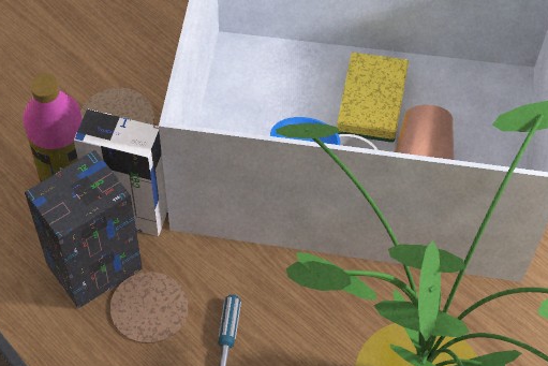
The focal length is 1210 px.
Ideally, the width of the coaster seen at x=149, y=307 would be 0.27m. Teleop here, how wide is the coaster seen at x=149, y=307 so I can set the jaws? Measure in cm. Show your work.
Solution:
Distance ≈ 137.7 cm
Edge pixels: (110, 307), (187, 307)
Size in the image = 187 - 110 = 77 px
Real size = distance · size in the image / focal length = 137.7 · 77 / 1210 = 8.8 cm
